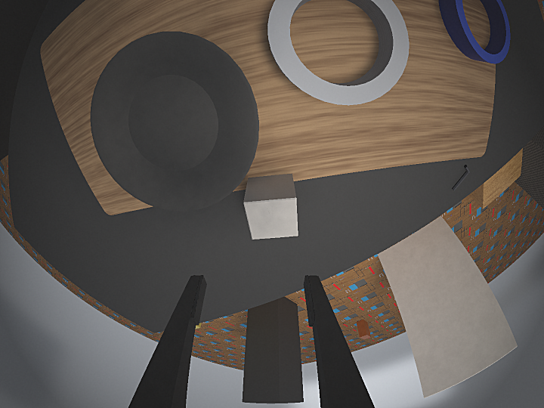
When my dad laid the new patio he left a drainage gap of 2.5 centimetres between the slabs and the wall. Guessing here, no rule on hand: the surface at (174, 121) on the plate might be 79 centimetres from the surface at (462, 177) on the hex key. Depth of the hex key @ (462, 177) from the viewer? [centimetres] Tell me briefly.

19.3 cm or so.

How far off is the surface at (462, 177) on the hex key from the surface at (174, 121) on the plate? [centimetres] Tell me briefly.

Straight line: 32.7 cm.

